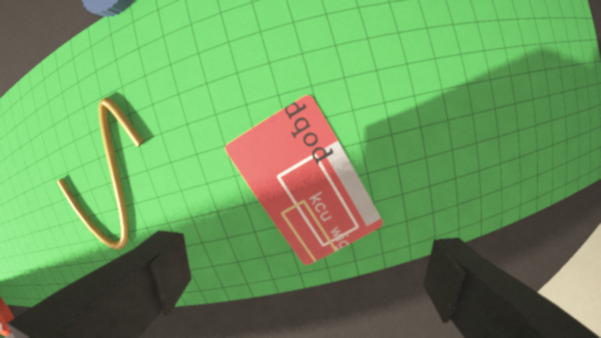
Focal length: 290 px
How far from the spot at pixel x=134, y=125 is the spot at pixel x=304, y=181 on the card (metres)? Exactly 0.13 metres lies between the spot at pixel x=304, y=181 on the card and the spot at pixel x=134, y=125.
0.13
